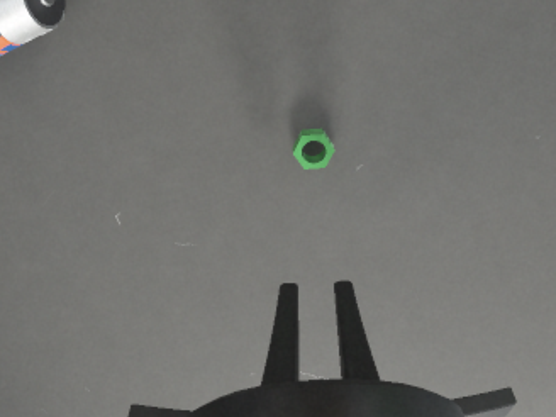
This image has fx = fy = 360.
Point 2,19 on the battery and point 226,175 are 10 cm apart.
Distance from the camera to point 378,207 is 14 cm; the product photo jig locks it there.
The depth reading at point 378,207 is 14 cm.
